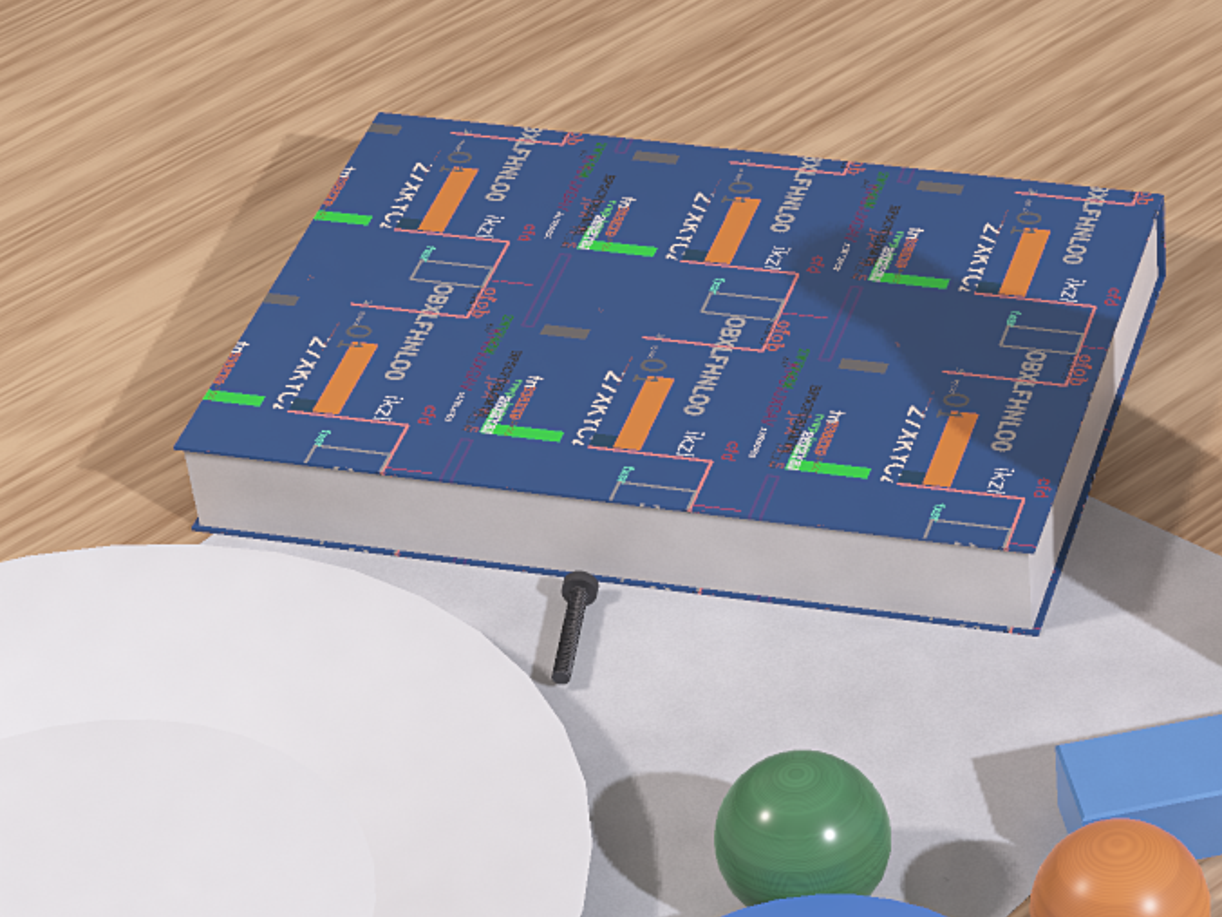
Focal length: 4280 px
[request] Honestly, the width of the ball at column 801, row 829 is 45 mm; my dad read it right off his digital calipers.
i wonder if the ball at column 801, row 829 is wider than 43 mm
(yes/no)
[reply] Yes
